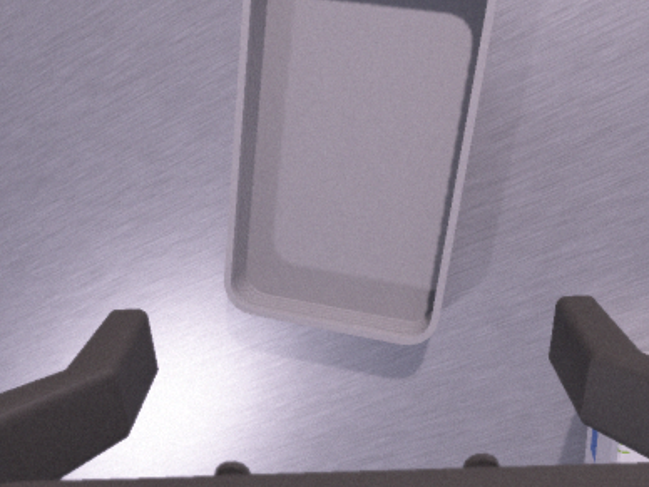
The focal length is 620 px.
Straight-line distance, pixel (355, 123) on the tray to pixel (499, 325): 4 in.
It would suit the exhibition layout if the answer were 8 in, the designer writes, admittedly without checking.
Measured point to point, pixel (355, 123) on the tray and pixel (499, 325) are 4 in apart.
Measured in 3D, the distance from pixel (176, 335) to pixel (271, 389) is 2 in.
